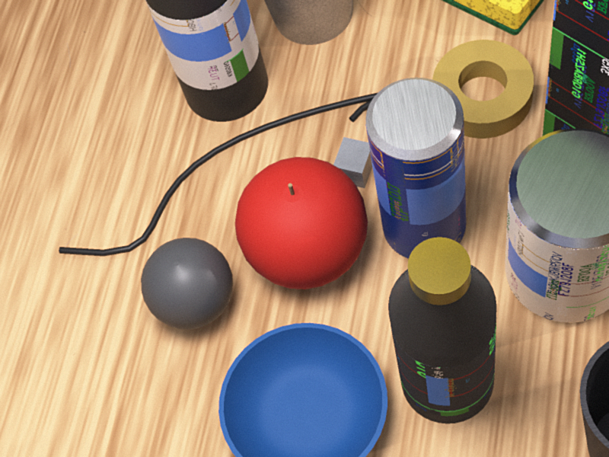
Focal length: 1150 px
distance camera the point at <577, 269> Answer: approximately 62.6 cm
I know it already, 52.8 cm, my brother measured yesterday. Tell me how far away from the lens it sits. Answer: 52.8 cm
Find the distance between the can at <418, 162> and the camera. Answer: approximately 51.9 cm
